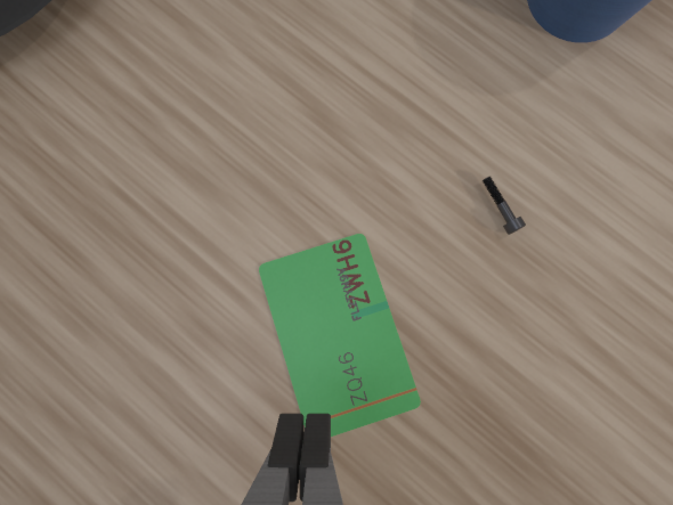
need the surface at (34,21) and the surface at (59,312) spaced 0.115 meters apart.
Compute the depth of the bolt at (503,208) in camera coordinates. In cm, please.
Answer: 24.9
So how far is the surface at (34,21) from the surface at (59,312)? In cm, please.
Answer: 15.6
